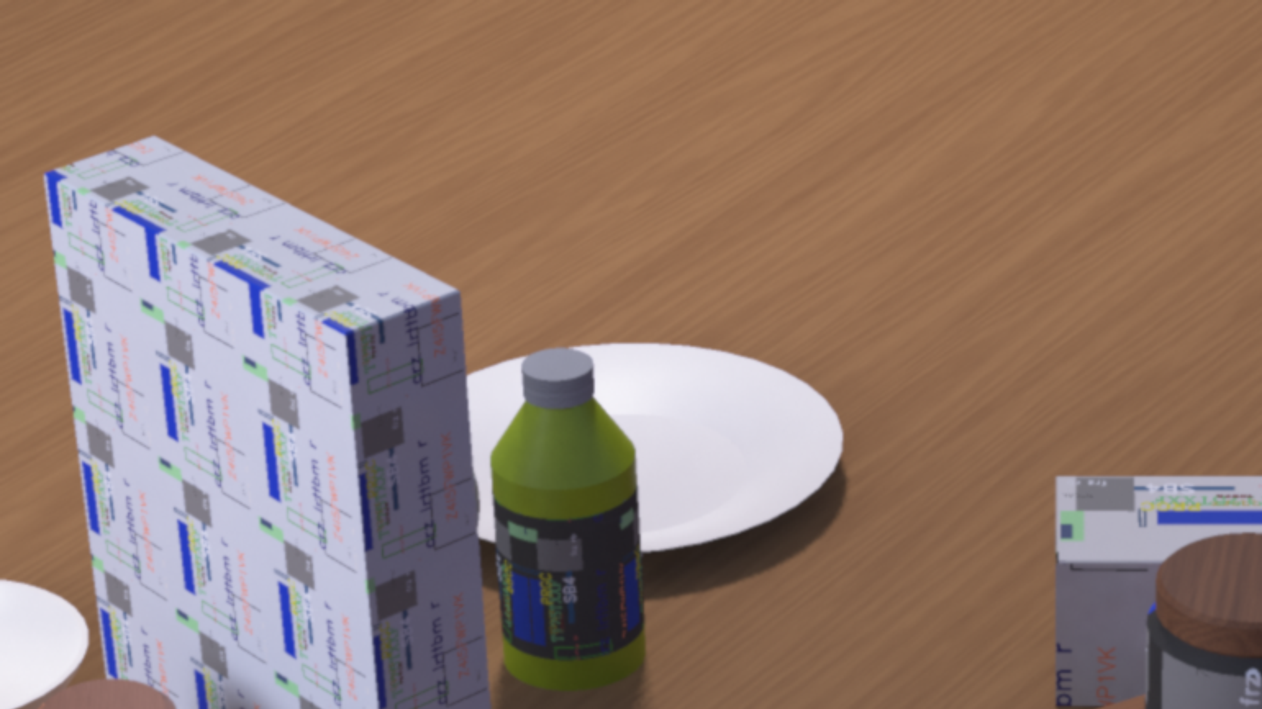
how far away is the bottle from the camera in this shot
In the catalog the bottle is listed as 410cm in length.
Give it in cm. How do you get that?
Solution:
410cm can't be right, so I'll go by the picture.
Physical span: about 14.7 cm
Opposite edges: (556, 348), (577, 690)
Span in pixels = sqrt((577 - 556)^2 + (690 - 348)^2) = 343 px
Focal length: about 4210 px
Distance = focal length * physical span / span in pixels = 4210 * 14.7 / 343 = 180.4 cm
